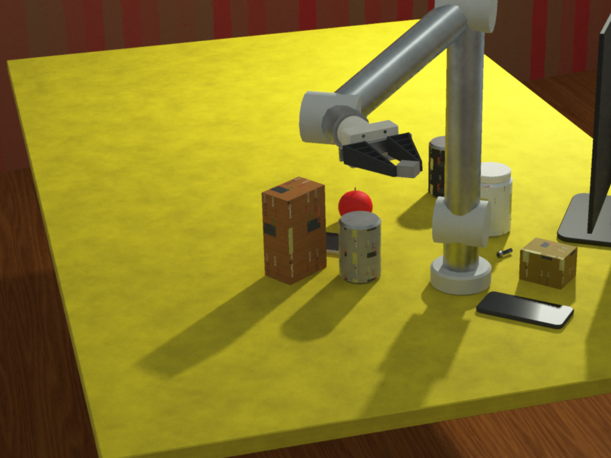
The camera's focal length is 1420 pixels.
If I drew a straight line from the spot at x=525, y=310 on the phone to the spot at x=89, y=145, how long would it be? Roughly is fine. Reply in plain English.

It's about 4 feet.

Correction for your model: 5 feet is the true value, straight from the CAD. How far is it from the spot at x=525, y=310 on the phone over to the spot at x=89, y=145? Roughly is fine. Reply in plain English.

The answer is 5 feet.

